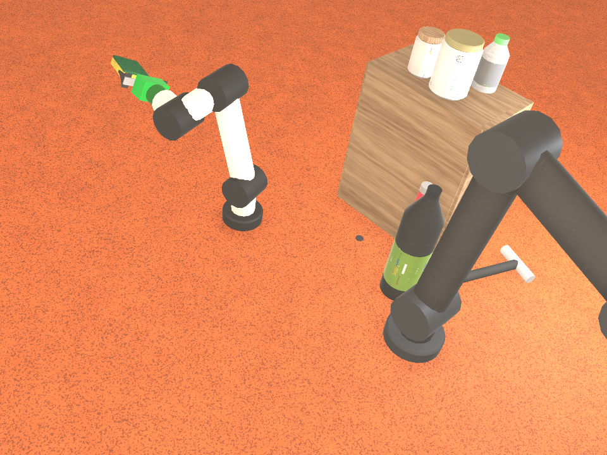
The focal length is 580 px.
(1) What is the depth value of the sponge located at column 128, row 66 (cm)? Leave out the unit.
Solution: 139.5
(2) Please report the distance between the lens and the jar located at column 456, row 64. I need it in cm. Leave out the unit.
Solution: 120.5
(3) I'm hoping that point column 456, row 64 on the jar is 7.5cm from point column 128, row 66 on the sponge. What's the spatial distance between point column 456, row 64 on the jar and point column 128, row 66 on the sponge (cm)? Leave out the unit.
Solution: 76
